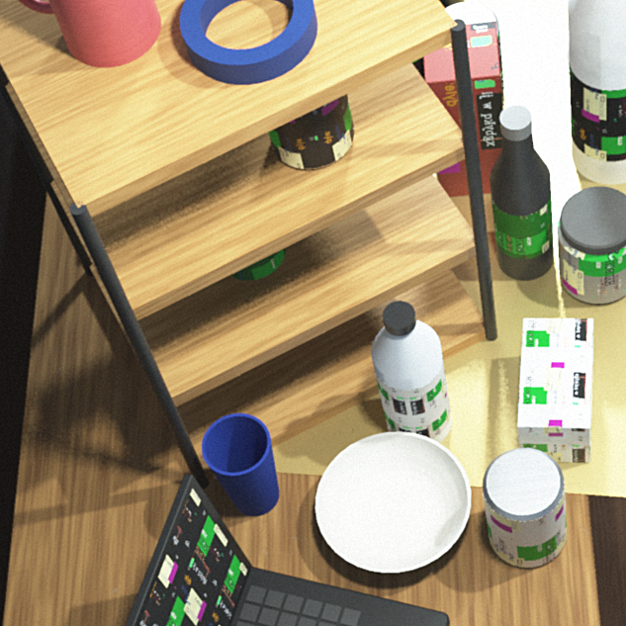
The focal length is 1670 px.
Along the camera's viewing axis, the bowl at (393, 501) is 1.62 meters out.
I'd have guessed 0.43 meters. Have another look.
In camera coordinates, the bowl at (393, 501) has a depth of 1.62 meters.
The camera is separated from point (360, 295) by 1.56 meters.
